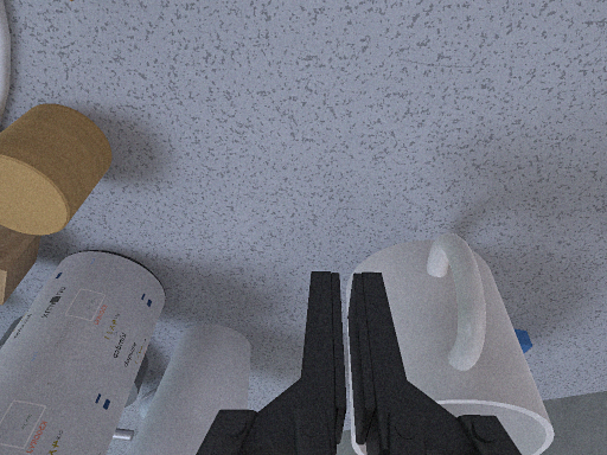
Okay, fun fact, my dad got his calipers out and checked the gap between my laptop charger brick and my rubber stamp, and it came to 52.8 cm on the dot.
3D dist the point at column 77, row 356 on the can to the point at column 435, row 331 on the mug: 16.5 cm.
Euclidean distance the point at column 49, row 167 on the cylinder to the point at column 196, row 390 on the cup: 15.4 cm.
